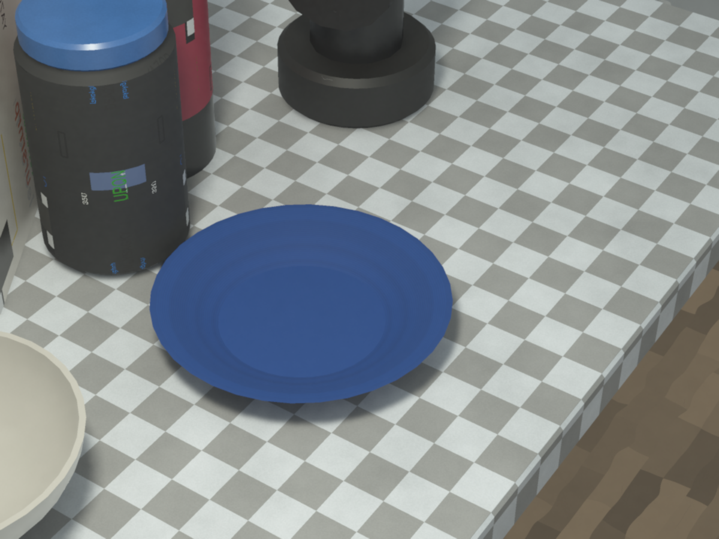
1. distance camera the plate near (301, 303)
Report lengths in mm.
788 mm.
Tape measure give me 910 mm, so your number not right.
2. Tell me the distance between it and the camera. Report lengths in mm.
910 mm.
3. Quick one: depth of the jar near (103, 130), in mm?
859 mm.
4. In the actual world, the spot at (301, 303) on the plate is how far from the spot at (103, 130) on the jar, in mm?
155 mm.
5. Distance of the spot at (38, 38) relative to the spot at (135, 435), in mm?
223 mm.
